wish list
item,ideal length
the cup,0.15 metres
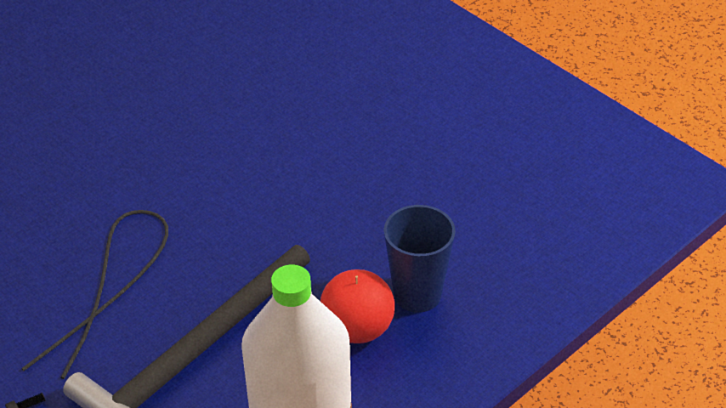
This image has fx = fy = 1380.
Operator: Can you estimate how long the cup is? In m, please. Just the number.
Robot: 0.11
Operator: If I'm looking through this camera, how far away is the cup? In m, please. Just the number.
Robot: 1.4
